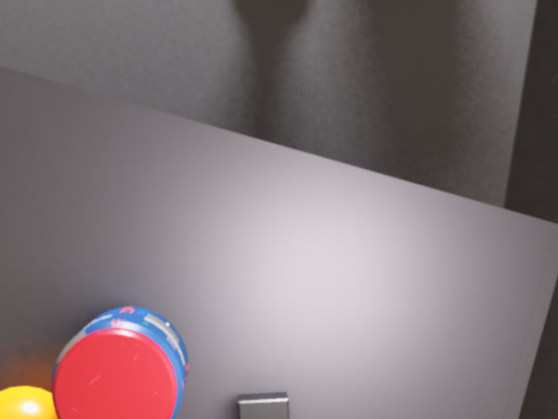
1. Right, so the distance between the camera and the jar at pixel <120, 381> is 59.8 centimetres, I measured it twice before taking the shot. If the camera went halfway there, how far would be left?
29.9 centimetres.
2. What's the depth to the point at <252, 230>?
70.3 centimetres.
